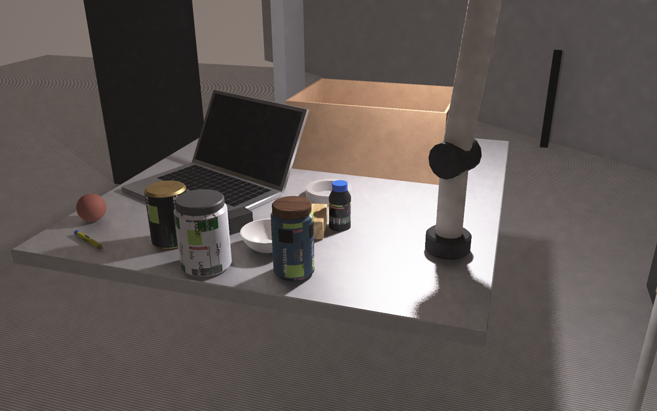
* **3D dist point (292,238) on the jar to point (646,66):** 2.797 metres.
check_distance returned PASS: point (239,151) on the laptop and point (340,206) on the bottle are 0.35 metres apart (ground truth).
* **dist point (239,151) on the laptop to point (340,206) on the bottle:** 0.35 metres.
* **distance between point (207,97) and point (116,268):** 3.607 metres.
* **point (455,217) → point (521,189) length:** 1.908 metres.
